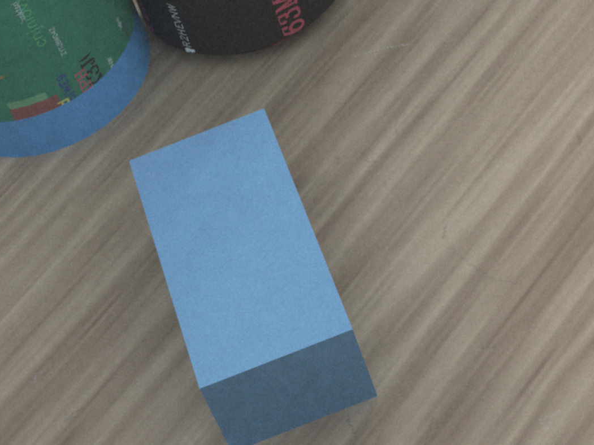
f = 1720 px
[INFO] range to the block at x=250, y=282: 40.3 cm
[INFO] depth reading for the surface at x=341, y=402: 40.5 cm
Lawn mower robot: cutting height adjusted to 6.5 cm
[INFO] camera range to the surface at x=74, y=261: 45.9 cm
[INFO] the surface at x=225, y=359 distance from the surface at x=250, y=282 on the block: 2.2 cm
